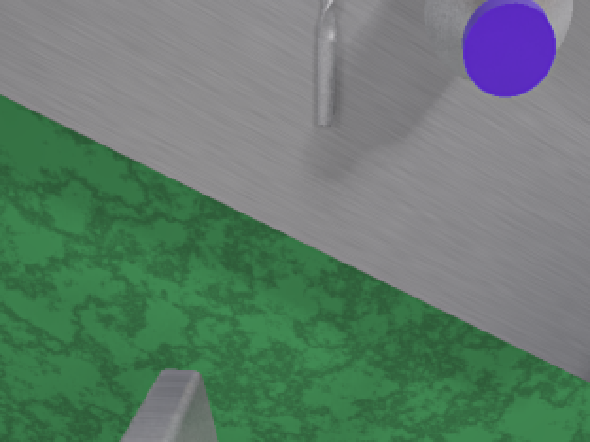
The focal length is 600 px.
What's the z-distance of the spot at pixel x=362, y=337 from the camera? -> 1457 millimetres
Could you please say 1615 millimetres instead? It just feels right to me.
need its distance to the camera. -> 1457 millimetres
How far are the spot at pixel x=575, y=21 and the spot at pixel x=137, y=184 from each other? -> 1121 millimetres
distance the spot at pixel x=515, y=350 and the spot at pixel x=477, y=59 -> 1332 millimetres
